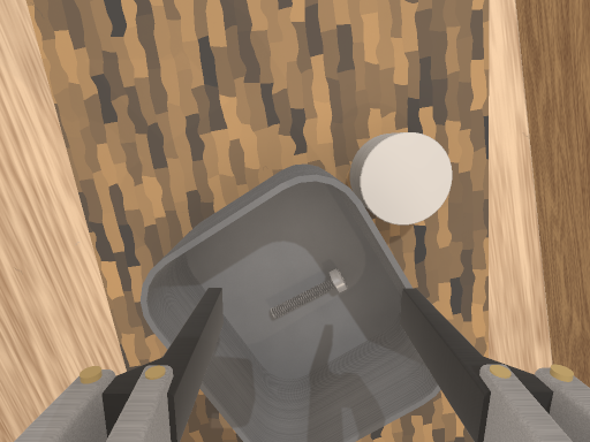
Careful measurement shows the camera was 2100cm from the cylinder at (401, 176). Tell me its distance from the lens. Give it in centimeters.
About 19.8cm, going by the photo. Is 2100cm a typo?
